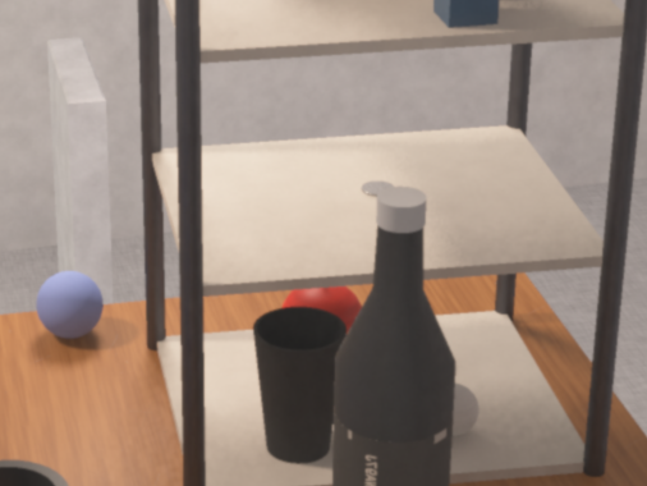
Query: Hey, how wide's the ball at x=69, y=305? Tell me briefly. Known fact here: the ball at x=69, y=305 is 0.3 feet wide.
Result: 0.3 feet
